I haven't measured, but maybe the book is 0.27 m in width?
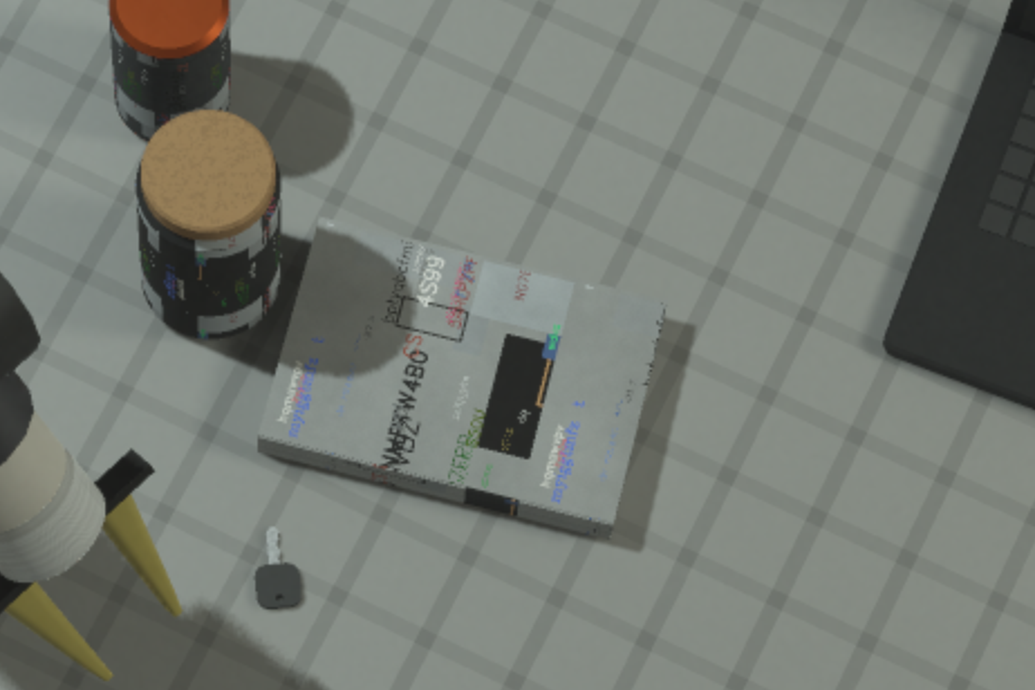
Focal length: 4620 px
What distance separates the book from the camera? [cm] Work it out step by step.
Physical size ≈ 14.0 cm
Edge pixels: (432, 493), (490, 258)
Apparent size = √((490 − 432)² + (493 − 258)²) = 242 px
Distance = focal length × physical size ÷ apparent size = 4620 × 14.0 ÷ 242 = 267.3 cm
